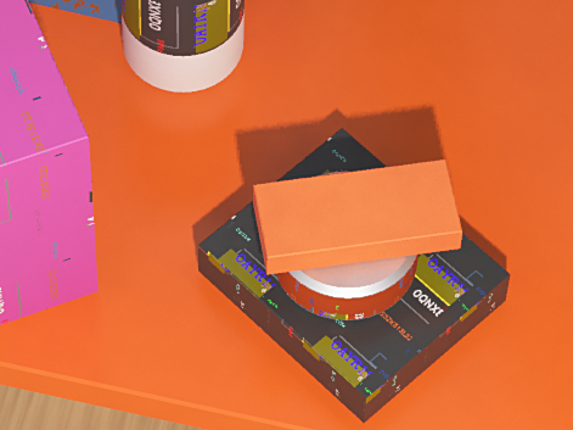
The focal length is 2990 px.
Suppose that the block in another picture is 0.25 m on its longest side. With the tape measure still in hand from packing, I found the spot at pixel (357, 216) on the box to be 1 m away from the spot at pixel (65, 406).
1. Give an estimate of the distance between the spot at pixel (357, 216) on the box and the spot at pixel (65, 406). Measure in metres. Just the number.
1
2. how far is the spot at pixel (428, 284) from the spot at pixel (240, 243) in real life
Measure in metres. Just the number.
0.14
